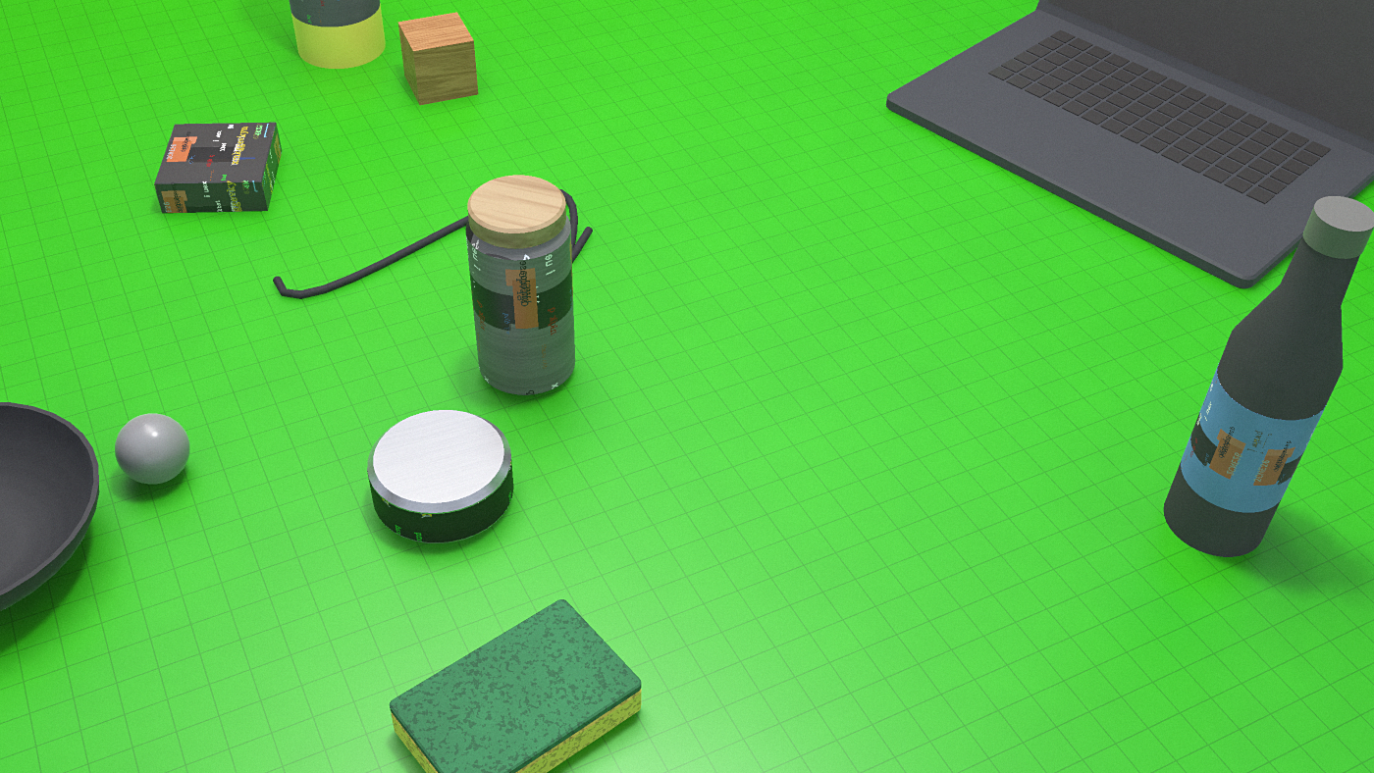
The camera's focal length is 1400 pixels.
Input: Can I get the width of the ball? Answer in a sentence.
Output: The true width of the ball is 4.2 cm.
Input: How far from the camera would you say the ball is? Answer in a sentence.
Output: The z-distance from the camera to the ball is 82.7 cm.
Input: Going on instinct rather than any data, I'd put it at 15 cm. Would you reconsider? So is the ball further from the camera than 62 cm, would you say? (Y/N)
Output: Y.
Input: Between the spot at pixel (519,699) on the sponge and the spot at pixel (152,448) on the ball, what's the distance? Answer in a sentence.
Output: Measured in 3D, the distance from the spot at pixel (519,699) on the sponge to the spot at pixel (152,448) on the ball is 28.2 cm.
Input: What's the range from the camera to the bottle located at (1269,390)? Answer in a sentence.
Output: The scene depth at the bottle located at (1269,390) is 74.9 cm.
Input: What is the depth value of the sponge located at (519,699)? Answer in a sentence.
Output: The scene depth at the sponge located at (519,699) is 72 cm.
